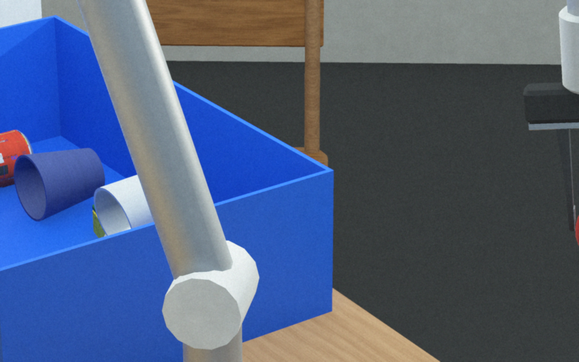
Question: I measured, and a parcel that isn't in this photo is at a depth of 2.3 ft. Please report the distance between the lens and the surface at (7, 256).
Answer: It's about 7.2 ft away.

